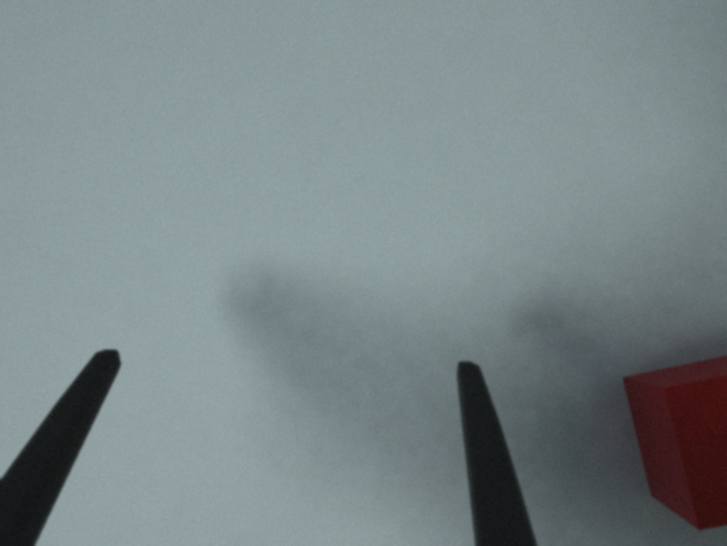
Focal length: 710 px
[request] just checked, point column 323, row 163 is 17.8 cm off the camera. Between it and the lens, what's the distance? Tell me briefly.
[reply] 17.8 cm.
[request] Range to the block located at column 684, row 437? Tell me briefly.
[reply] It's 14.1 cm away.
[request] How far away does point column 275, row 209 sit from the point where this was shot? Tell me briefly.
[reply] The camera is 17.8 cm from point column 275, row 209.
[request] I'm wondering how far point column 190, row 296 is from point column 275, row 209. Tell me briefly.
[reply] 3 cm
